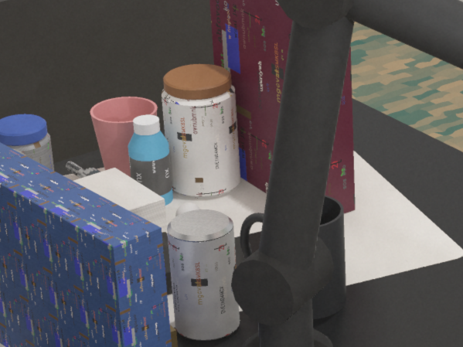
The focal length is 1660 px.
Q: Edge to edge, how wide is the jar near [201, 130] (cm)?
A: 8 cm.
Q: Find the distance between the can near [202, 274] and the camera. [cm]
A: 165 cm.
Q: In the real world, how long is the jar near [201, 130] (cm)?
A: 16 cm.
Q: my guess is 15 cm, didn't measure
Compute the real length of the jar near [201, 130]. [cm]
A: 16 cm.
